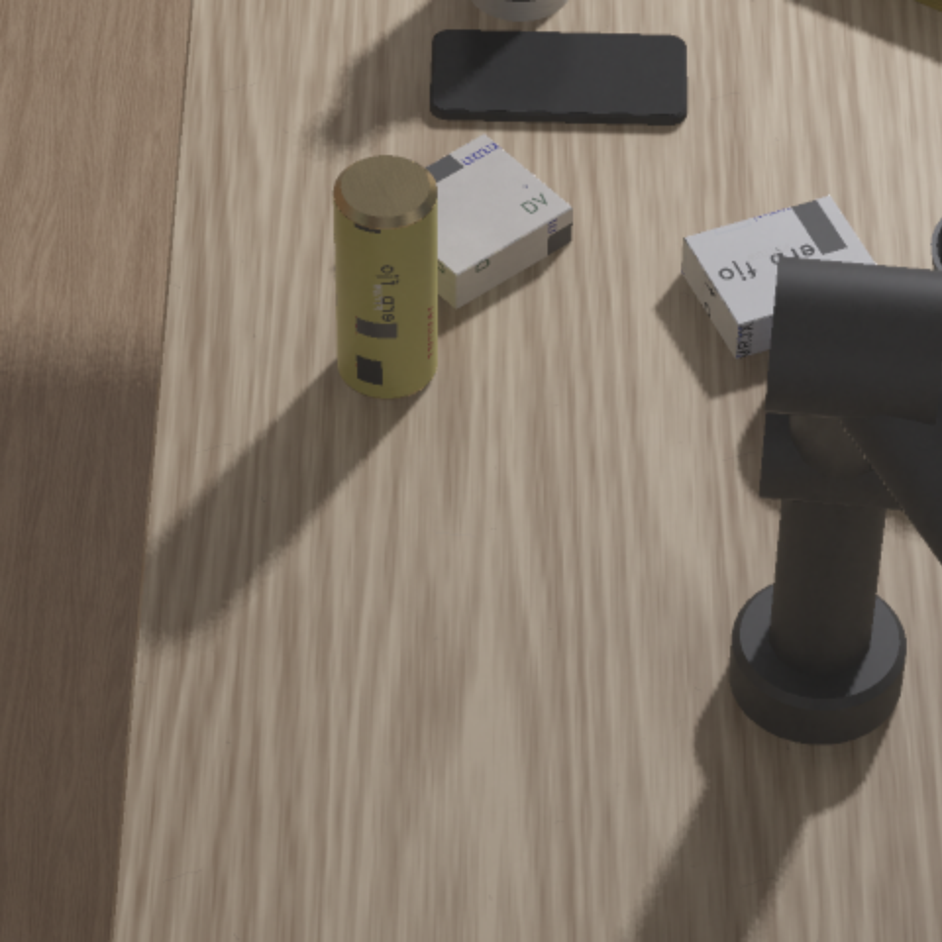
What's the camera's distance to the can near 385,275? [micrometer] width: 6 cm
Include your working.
Real size = 6.0 cm (from the question)
Edges: (336, 276), (436, 276)
Size in the image = 436 - 336 = 100 px
Focal length: about 4170 px
Depth = focal length * real size / size in the image = 4170 * 6.0 / 100 = 250.2 cm
